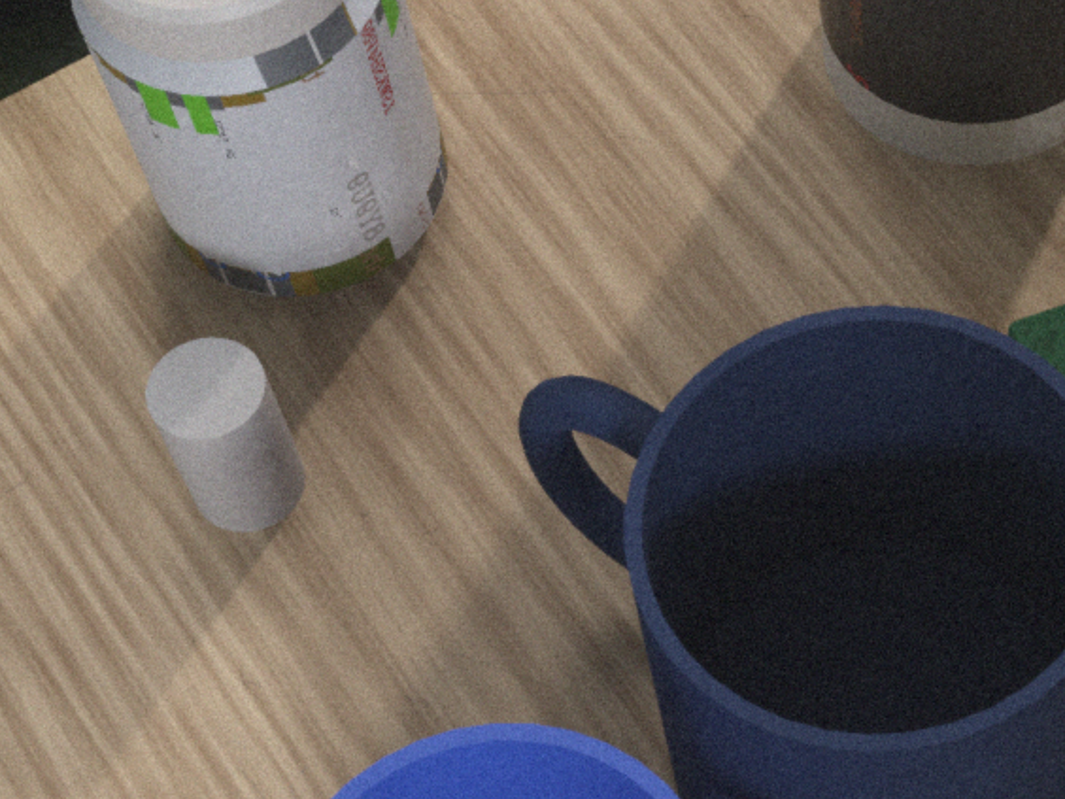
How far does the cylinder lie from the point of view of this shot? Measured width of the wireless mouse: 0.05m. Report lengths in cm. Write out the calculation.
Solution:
Physical size ~ 2.3 cm
Opposite edges: (174, 461), (279, 408)
Size in the image = sqrt((279 - 174)**2 + (461 - 408)**2) = 118 px
Focal length ~ 2740 px
Distance from the camera = focal length * physical size / size in the image = 2740 * 2.3 / 118 = 53.4 cm
